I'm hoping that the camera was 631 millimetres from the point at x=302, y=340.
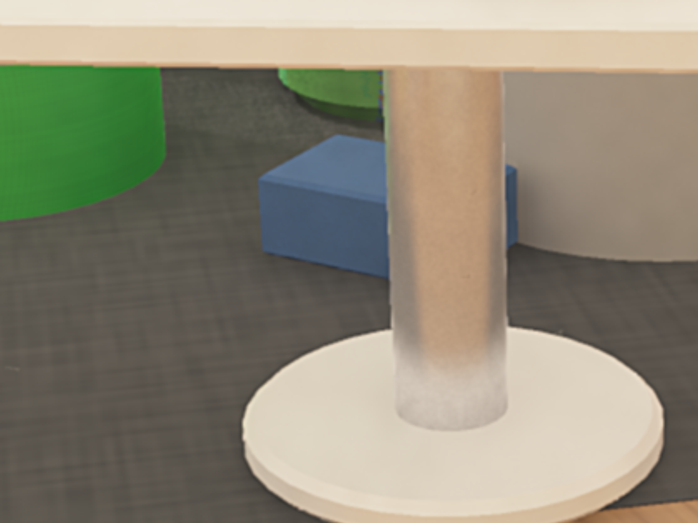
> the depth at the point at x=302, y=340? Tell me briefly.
Roughly 495 millimetres.
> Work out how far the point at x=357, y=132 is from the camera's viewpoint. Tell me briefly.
It's 619 millimetres away.
